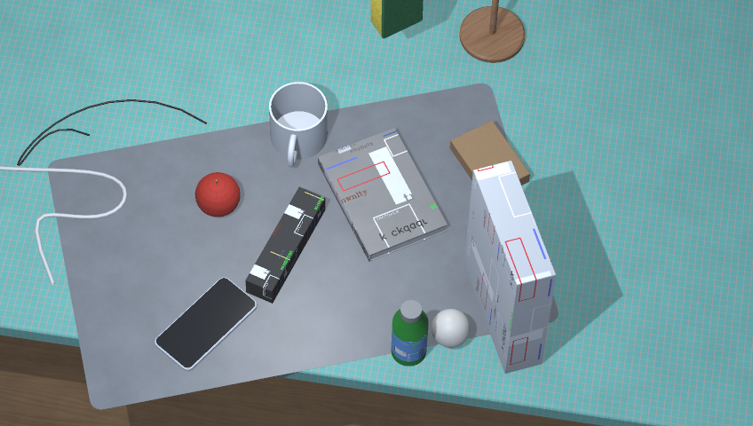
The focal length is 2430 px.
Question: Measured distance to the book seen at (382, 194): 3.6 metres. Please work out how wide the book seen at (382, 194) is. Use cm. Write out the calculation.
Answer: Distance = 360.0 cm (as stated)
Edges: (344, 213), (419, 174)
Span in pixels = sqrt((419 - 344)^2 + (213 - 174)^2) = 85 px
Physical span = distance * span in pixels / focal length = 360.0 * 85 / 2430 = 12.6 cm
